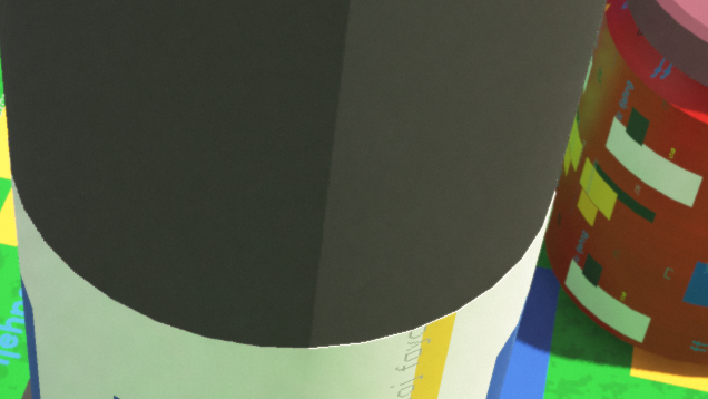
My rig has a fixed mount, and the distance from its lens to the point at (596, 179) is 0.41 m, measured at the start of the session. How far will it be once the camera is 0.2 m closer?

0.21 m

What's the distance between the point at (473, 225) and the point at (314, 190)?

0.028 m

